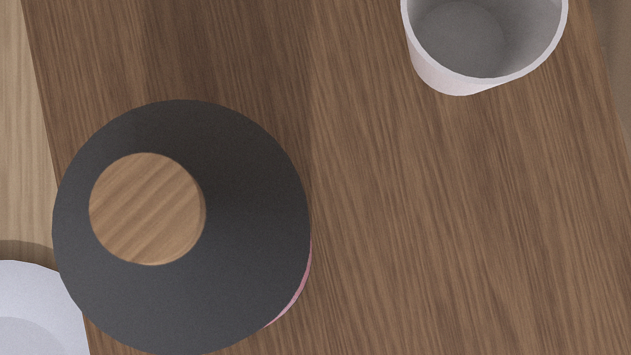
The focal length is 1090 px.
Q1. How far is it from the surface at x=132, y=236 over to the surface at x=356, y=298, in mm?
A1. Somewhere around 320 mm.

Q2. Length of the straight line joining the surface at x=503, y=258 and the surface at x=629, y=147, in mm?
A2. Just about 301 mm.

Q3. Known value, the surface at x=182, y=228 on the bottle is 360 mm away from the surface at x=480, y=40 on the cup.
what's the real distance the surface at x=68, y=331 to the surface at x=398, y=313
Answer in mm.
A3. I get 339 mm.

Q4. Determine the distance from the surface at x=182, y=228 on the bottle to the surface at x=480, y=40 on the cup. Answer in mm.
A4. No need to estimate: it's 360 mm.

